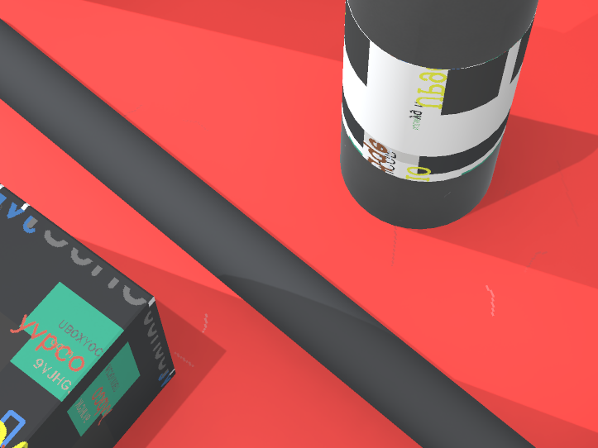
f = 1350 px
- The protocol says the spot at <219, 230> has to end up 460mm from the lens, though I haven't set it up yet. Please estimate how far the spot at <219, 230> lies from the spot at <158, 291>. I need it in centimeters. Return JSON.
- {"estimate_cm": 3.8}
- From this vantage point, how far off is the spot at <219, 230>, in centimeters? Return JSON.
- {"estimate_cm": 48.6}
